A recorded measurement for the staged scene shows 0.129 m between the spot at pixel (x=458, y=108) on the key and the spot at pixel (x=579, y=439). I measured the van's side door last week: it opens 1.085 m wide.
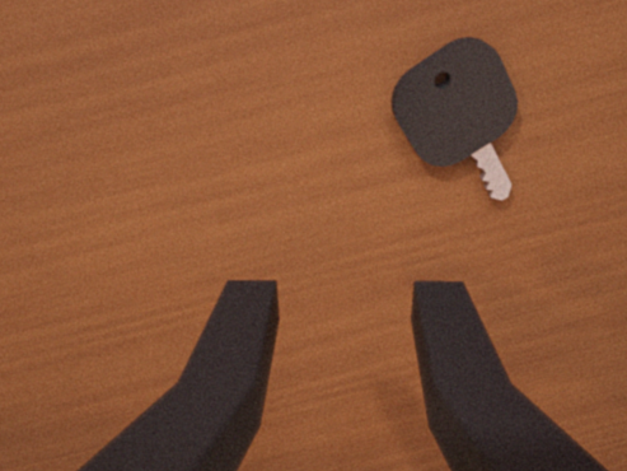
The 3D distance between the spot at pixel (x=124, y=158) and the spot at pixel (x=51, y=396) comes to 0.065 m.
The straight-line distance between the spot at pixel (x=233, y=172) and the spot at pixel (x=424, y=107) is 0.036 m.
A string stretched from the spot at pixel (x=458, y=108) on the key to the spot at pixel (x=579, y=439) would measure 0.129 m.
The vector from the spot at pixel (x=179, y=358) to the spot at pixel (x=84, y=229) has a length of 0.038 m.
